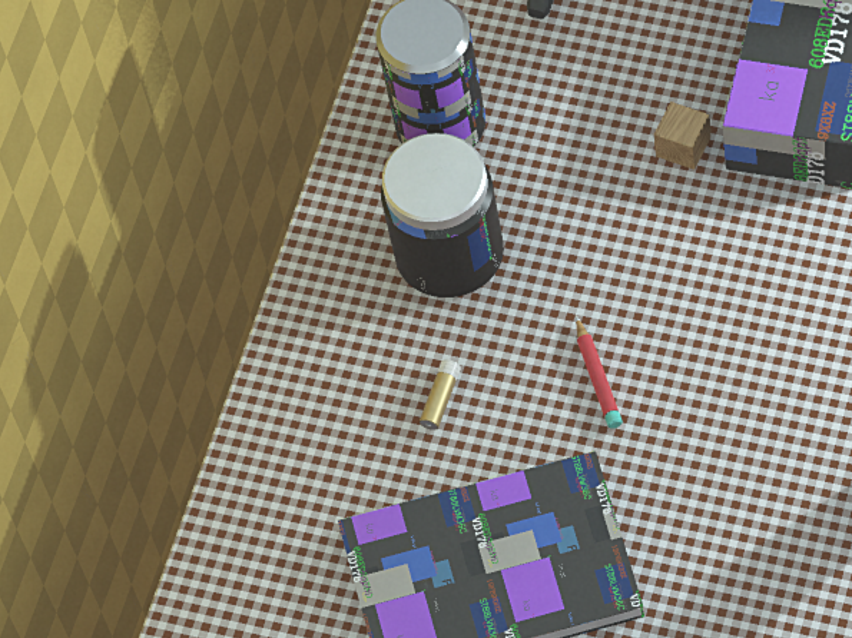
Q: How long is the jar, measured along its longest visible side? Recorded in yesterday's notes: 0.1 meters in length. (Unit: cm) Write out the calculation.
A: Actual size ≈ 10.0 cm (as stated)
No estimate is needed, so the answer is 10.0 cm.
